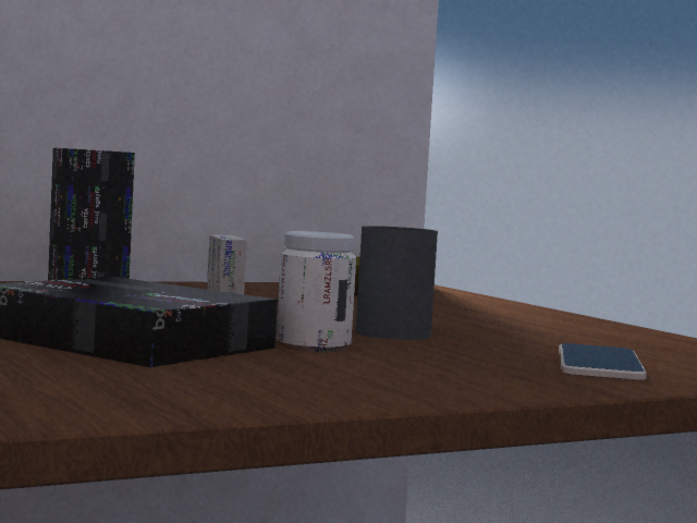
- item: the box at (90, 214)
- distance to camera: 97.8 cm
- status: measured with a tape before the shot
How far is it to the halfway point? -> 48.9 cm.
